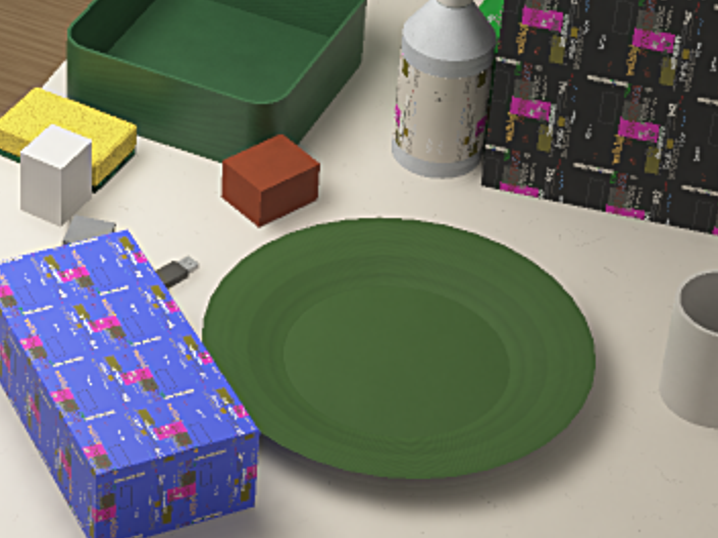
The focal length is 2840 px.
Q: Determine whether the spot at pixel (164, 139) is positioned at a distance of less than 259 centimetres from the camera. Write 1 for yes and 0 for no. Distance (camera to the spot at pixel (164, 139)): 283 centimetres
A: 0
